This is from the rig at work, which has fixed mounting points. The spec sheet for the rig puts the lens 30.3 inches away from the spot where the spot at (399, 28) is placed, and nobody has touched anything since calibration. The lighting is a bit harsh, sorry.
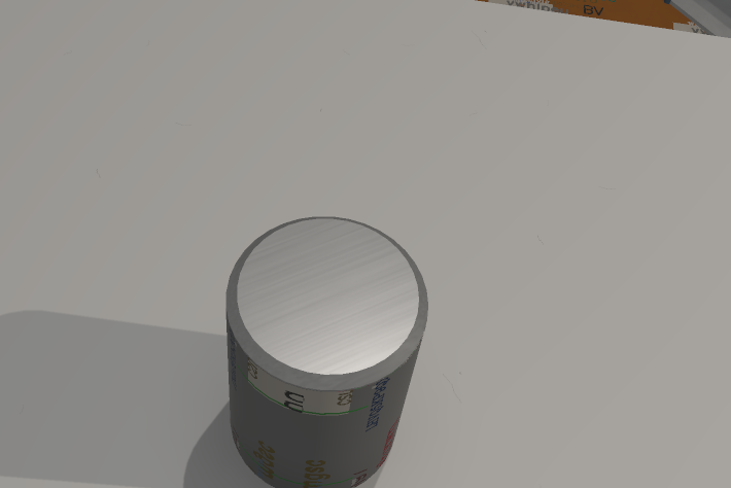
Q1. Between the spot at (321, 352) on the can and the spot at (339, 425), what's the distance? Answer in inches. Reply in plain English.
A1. It comes to 1.8 inches.

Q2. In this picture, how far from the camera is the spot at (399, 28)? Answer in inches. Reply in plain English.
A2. 30.3 inches from the camera.

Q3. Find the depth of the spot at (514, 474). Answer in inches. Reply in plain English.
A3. That's 22.7 inches.

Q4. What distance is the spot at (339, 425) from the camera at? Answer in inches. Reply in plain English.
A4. That's 18.9 inches.

